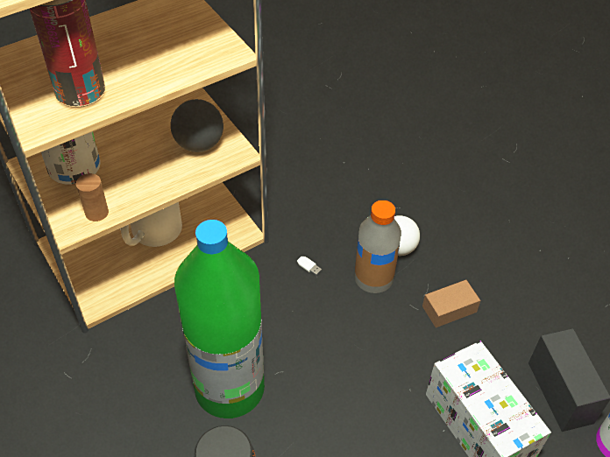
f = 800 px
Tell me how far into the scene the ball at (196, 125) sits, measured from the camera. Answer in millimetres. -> 980 mm.
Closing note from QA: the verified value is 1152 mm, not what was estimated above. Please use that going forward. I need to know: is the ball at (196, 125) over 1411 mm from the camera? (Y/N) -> N.
